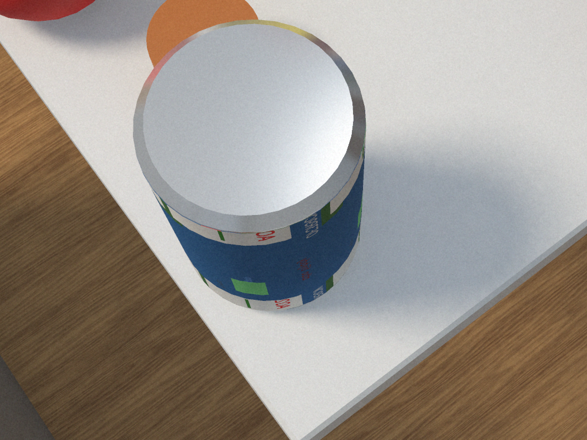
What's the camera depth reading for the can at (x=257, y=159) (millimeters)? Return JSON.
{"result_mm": 295}
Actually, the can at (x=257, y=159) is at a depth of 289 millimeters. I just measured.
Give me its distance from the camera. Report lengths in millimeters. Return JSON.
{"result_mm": 289}
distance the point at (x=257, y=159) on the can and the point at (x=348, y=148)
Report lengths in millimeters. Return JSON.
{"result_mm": 28}
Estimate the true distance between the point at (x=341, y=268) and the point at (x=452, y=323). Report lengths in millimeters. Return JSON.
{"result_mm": 51}
